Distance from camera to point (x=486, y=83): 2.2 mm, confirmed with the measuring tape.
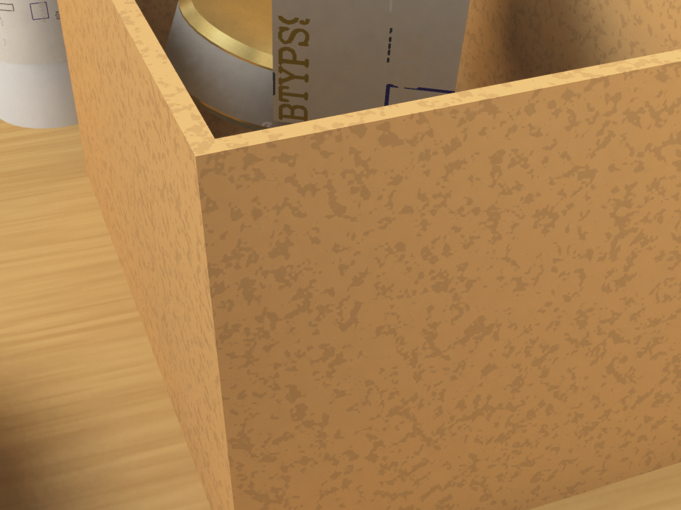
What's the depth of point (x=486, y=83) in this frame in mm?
I think there's been a mix-up: it looks like 574 mm, not 2.2 mm.

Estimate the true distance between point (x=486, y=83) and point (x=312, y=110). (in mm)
163 mm

